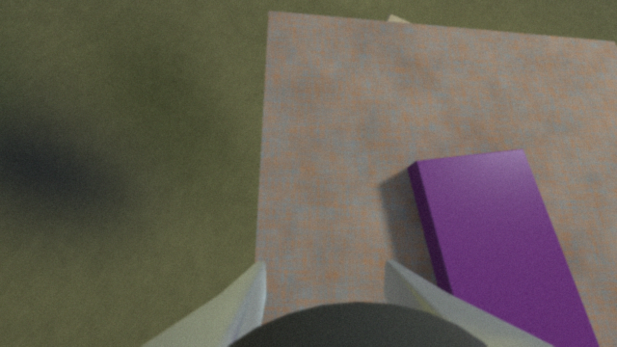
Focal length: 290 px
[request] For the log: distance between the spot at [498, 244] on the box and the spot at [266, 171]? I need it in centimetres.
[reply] I'd say 21.7 centimeters.
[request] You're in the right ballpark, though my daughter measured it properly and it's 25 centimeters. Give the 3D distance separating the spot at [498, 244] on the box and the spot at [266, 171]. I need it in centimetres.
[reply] It comes to 25 centimeters.
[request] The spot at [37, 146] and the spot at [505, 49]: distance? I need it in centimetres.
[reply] It comes to 160.6 centimeters.
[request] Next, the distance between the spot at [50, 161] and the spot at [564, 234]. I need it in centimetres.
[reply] 159.8 centimeters
